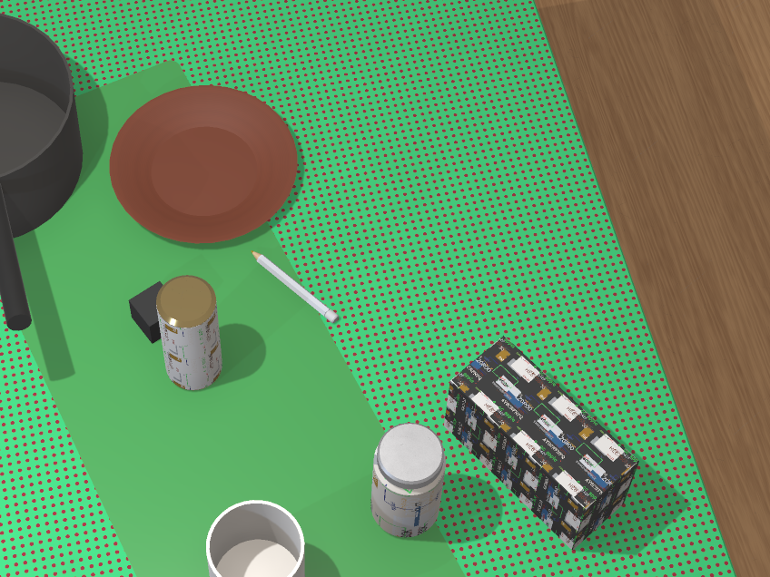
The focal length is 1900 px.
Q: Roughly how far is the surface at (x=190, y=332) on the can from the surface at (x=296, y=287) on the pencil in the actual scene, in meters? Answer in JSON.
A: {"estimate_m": 0.18}
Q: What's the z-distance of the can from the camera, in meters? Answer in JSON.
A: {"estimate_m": 1.68}
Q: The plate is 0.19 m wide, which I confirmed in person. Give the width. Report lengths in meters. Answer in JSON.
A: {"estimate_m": 0.19}
